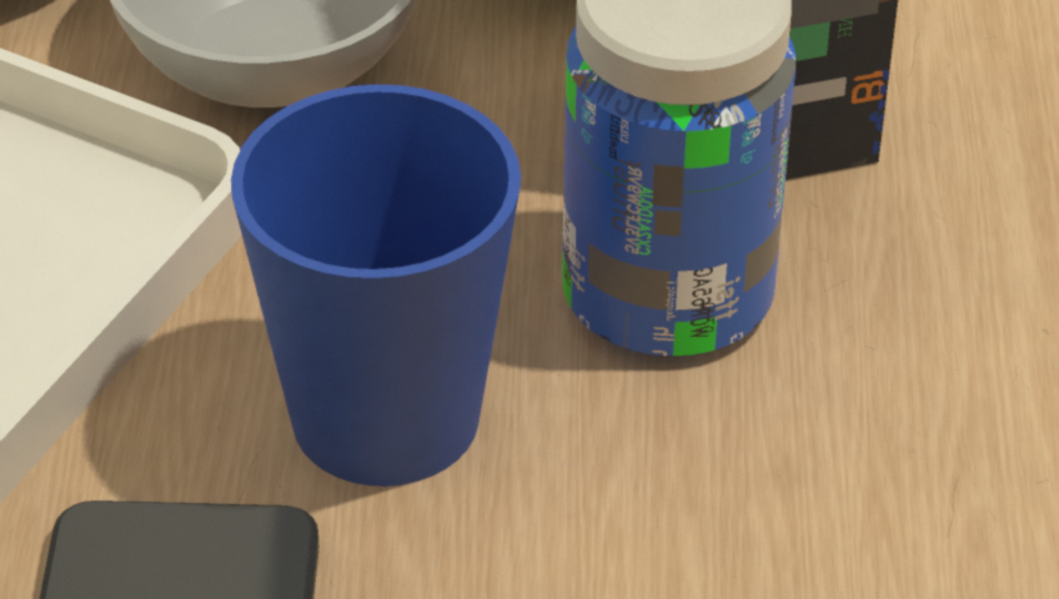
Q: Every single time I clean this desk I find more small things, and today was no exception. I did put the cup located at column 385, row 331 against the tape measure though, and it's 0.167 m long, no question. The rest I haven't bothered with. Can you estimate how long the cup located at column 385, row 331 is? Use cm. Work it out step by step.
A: Physical size ≈ 16.7 cm (given)
No estimate is needed, so the answer is 16.7 cm.
